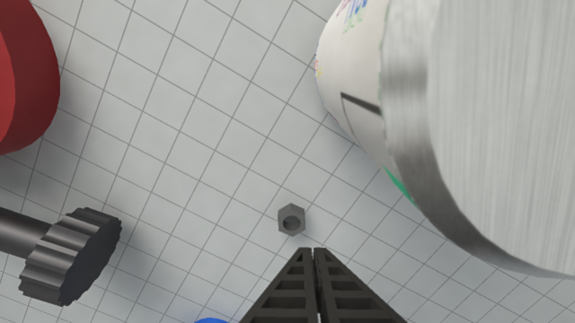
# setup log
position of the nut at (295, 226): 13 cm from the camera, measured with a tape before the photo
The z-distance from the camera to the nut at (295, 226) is 13 cm.
